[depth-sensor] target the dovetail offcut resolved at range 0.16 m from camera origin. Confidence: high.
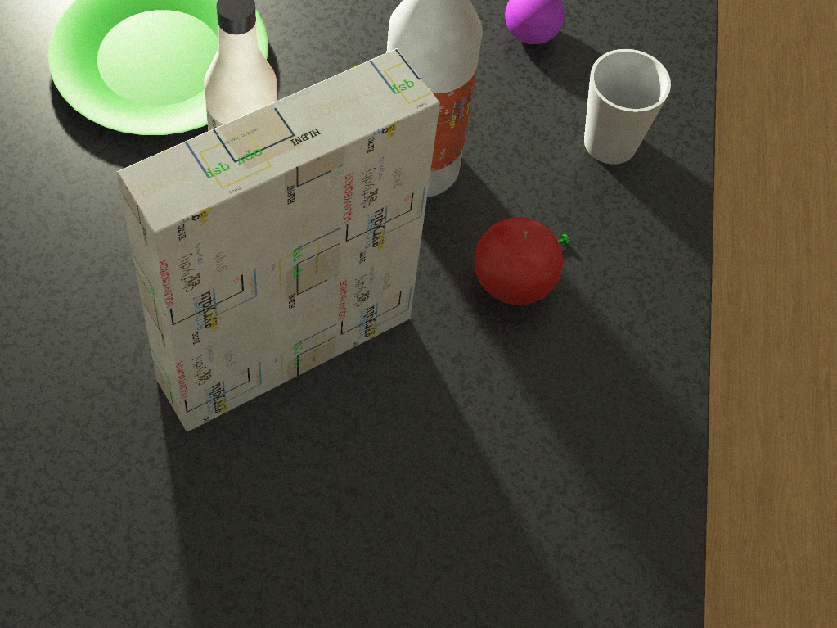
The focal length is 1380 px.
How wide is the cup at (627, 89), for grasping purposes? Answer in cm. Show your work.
Depth ≈ 121.0 cm
Edge pixels: (589, 88), (651, 123)
Span in pixels = √((651 − 589)² + (123 − 88)²) = 71 px
Actual span = depth × span in pixels ÷ focal length = 121.0 × 71 ÷ 1380 = 6.2 cm
